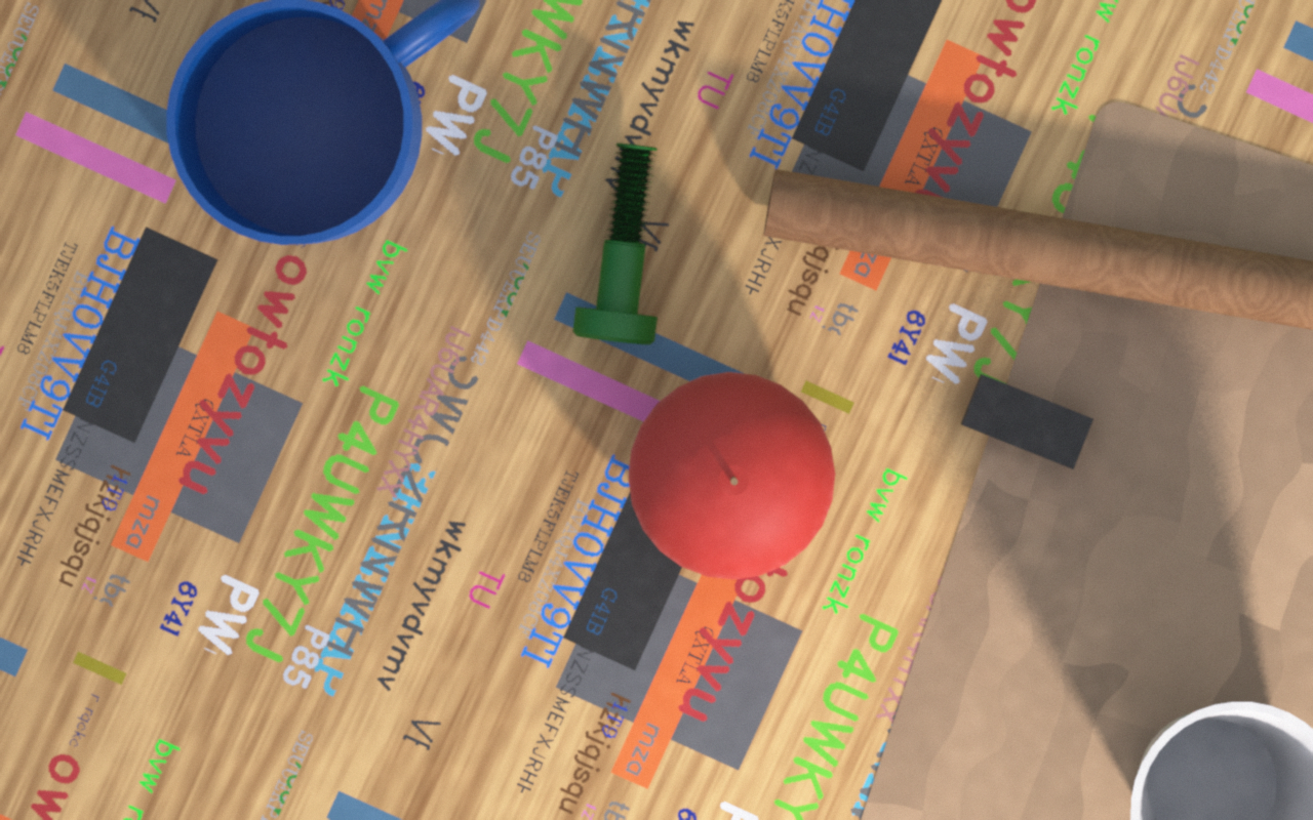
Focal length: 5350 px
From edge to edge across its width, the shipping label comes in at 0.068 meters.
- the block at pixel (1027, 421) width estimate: 0.02 meters
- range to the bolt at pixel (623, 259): 1.96 meters
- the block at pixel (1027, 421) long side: 0.04 meters
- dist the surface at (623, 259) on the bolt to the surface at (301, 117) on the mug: 0.13 meters
